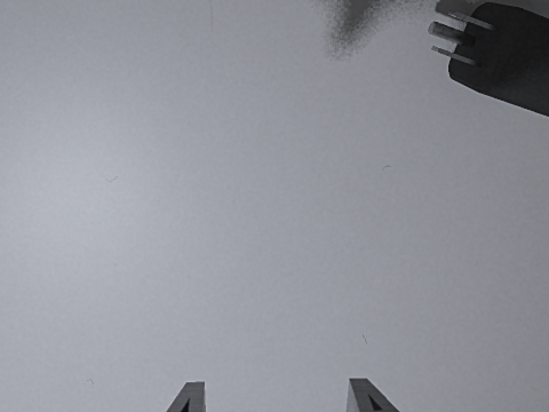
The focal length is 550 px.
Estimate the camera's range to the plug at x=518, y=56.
18.9 cm.

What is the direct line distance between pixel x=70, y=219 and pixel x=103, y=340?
6.6 cm.

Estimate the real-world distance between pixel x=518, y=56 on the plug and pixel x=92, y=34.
15.1 cm.

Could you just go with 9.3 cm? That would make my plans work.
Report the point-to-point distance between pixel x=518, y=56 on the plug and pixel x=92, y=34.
15.1 cm.

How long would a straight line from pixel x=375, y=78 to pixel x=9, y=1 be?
14.1 cm.

